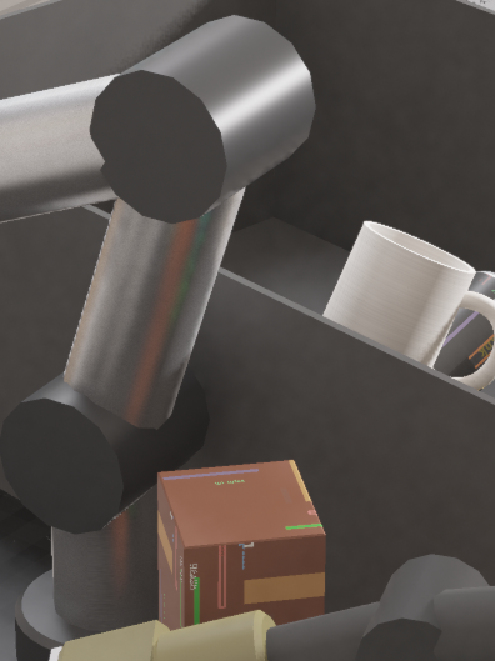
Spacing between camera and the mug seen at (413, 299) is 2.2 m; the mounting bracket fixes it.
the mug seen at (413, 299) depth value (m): 2.2
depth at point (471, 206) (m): 2.71
